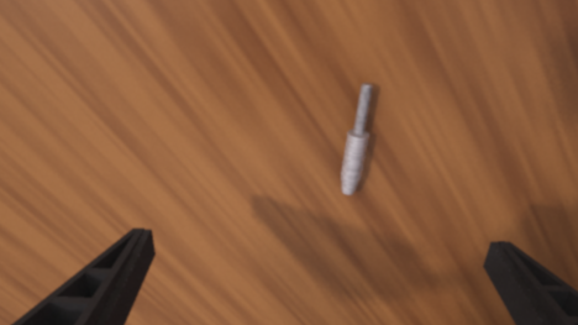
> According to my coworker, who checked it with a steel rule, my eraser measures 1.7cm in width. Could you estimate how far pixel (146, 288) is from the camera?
That's 19.6cm.
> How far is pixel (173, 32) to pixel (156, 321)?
About 13.9cm.
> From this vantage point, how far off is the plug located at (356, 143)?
15.1cm, roughly.
